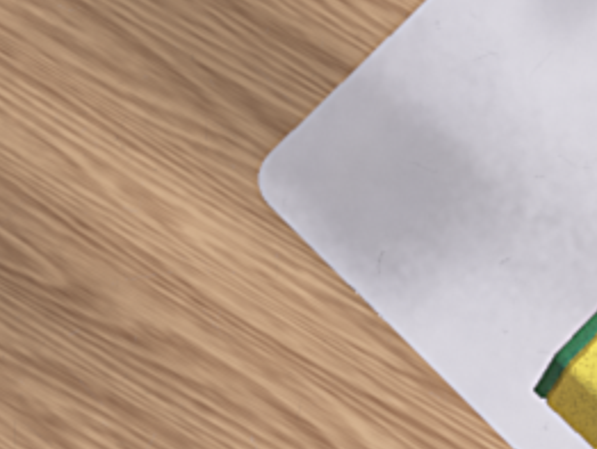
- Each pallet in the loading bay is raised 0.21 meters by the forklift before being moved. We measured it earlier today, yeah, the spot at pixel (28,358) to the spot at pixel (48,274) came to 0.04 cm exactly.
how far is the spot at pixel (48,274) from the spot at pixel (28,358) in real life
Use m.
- Roughly 0.04 meters. The 0.04 cm figure must have the wrong number or unit.
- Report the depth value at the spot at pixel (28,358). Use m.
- ~1.47 meters.
